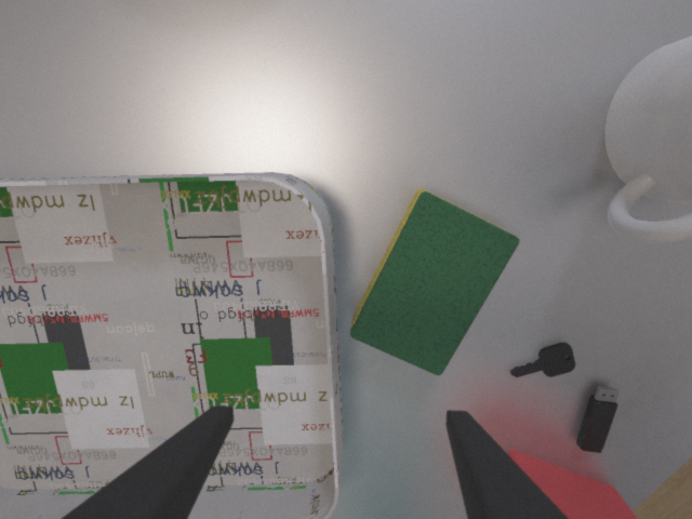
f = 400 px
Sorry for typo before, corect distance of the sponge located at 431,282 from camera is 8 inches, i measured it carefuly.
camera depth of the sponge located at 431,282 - 8 inches
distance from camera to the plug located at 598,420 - 9 inches
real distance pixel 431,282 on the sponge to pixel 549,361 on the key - 4 inches
